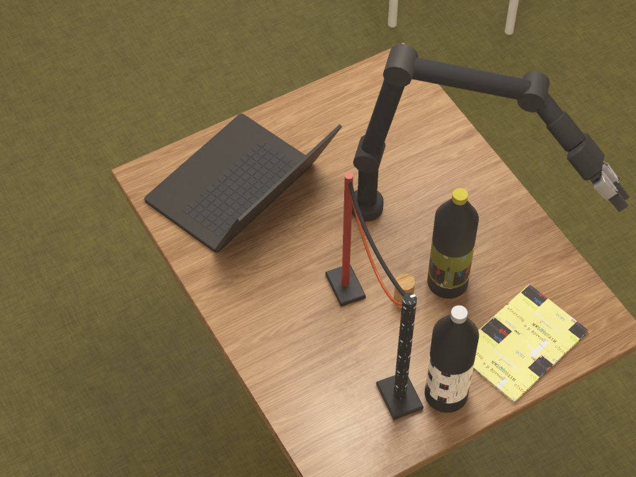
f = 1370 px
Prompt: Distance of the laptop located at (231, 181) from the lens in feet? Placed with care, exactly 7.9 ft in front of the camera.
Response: 7.9 ft

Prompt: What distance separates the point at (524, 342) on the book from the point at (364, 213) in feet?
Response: Around 1.2 ft

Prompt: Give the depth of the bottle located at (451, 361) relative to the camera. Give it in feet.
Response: Around 6.6 ft

